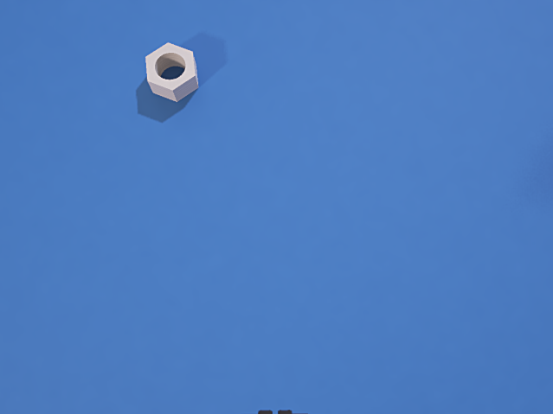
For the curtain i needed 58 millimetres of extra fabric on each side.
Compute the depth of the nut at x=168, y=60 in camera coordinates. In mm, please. 179 millimetres.
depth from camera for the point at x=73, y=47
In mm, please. 184 millimetres.
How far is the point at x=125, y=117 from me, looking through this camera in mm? 177 millimetres.
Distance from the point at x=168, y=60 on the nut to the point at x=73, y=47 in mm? 36 millimetres.
